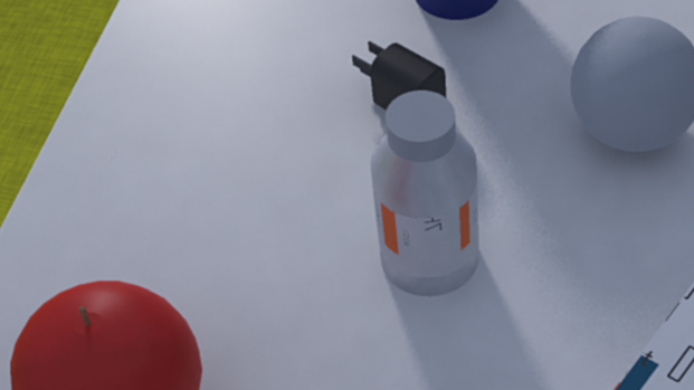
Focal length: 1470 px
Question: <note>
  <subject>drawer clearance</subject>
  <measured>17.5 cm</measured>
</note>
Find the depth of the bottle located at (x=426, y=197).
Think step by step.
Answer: Real size ≈ 4.6 cm
Edge pixels: (373, 195), (477, 191)
Size in the image = √((477 - 373)² + (195 - 191)²) = 104 px
Distance from the camera = focal length · real size / size in the image = 1470 · 4.6 / 104 = 65.0 cm
